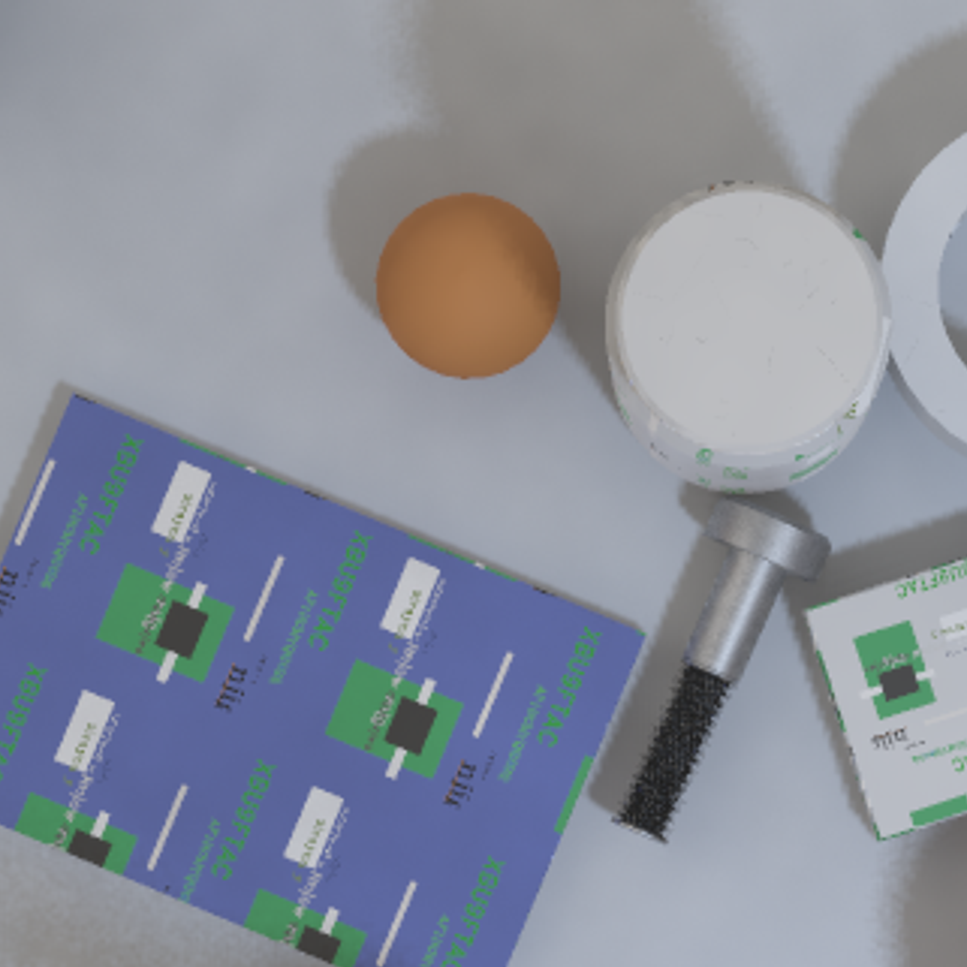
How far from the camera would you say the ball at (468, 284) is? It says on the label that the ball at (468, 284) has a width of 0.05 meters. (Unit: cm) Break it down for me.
Real size ~ 5.0 cm (your figure)
Endpoints: (378, 286), (558, 286)
Apparent size = 558 - 378 = 180 px
Focal length ~ 5670 px
Depth = focal length * real size / apparent size = 5670 * 5.0 / 180 = 157.5 cm
